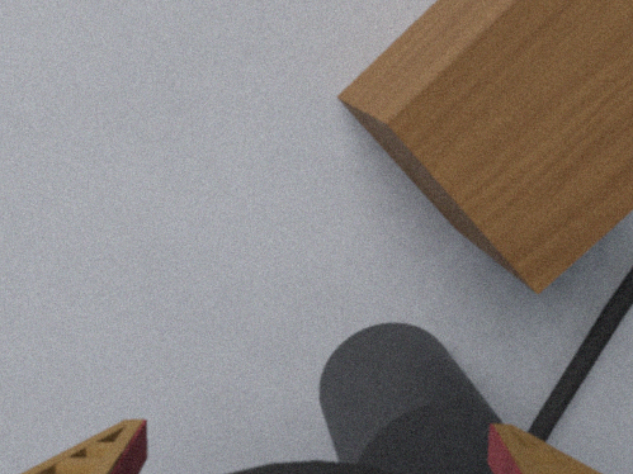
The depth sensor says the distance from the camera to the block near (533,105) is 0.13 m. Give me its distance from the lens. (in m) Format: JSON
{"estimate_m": 0.13}
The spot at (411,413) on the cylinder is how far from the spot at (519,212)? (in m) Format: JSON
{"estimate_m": 0.048}
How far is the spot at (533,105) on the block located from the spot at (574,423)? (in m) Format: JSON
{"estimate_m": 0.118}
